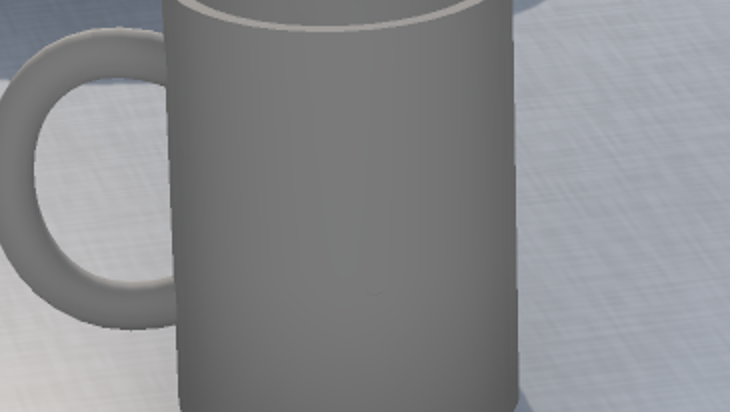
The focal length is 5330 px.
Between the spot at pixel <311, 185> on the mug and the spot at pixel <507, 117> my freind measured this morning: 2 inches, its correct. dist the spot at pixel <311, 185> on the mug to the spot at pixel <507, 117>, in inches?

2 inches

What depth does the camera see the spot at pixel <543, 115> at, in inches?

54.3 inches

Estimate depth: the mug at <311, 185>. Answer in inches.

45.7 inches

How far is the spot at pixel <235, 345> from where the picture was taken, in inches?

46.6 inches

